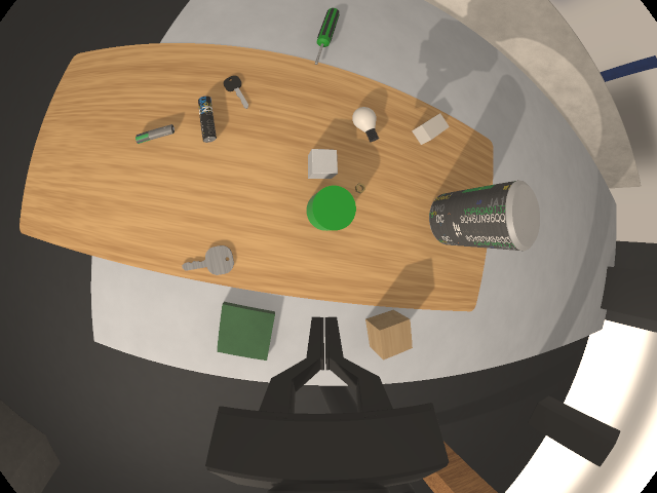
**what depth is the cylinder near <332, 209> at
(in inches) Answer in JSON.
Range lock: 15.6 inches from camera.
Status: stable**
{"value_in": 15.6}

